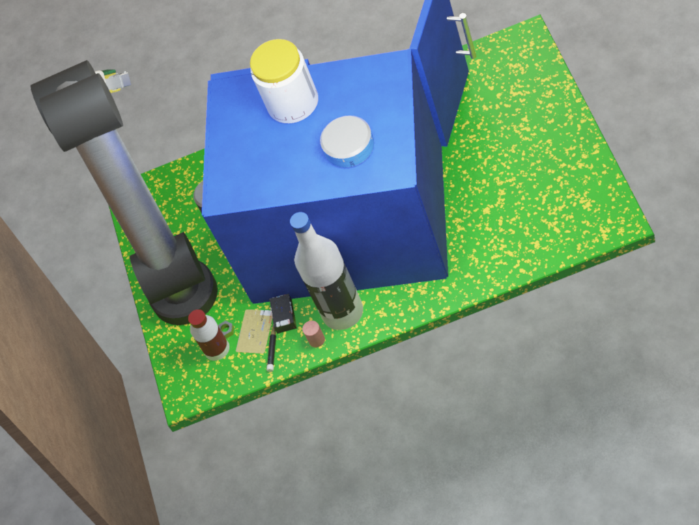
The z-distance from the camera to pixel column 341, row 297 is 8.9 feet.
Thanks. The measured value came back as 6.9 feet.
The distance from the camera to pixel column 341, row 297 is 6.9 feet.
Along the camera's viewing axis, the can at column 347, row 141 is 6.6 feet out.
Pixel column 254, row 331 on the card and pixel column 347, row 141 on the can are 1.1 feet apart.
